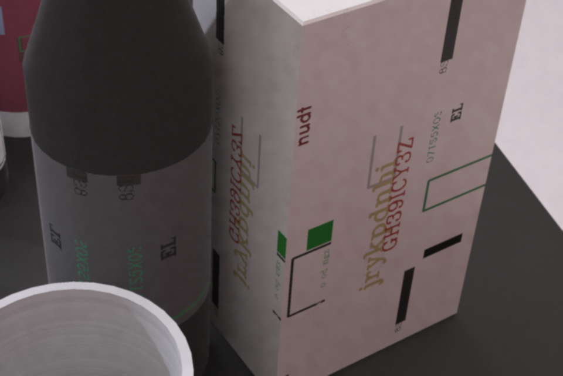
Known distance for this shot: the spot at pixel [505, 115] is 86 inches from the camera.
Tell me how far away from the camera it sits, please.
86 inches
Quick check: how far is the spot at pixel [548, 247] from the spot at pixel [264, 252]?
7 inches
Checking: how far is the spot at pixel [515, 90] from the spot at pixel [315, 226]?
77 inches
